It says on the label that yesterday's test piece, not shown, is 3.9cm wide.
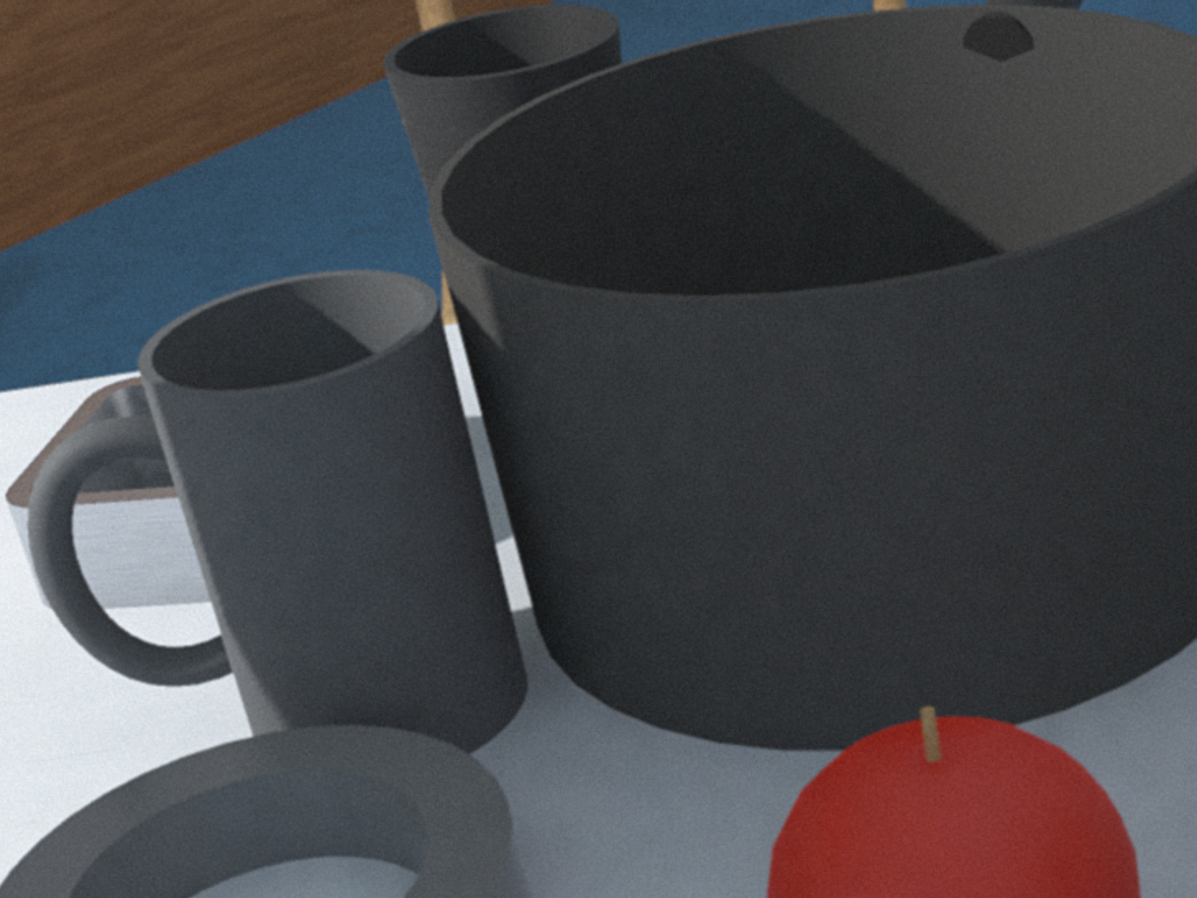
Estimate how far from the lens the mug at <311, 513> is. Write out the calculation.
True size: about 10.4 cm
Edges: (45, 594), (481, 491)
Size in the image = sqrt((481 - 45)^2 + (594 - 491)^2) = 448 px
Focal length: about 2320 px
Distance from the camera = focal length * true size / size in the image = 2320 * 10.4 / 448 = 53.9 cm
